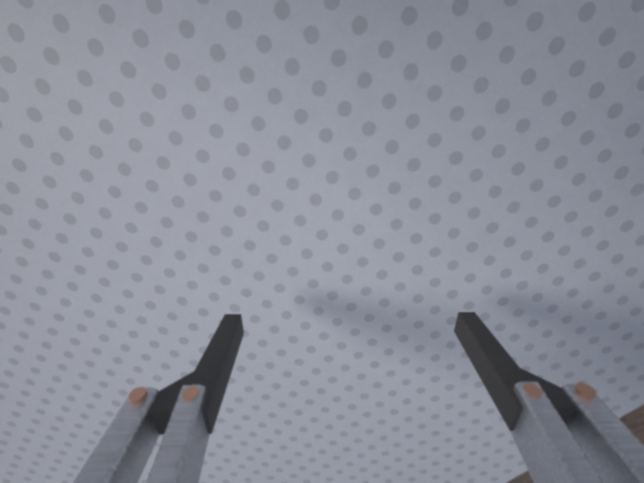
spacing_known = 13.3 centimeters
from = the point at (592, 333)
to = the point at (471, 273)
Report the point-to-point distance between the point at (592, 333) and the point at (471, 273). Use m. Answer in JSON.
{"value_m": 0.133}
